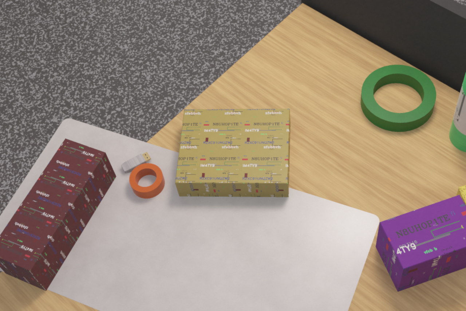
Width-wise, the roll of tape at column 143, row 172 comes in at 0.049 meters.
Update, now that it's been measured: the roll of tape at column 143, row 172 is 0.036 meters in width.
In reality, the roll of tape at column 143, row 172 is 0.036 meters wide.
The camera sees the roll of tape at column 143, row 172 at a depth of 0.782 meters.
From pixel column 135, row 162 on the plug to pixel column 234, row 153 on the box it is 0.116 meters.
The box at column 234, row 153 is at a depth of 0.757 meters.
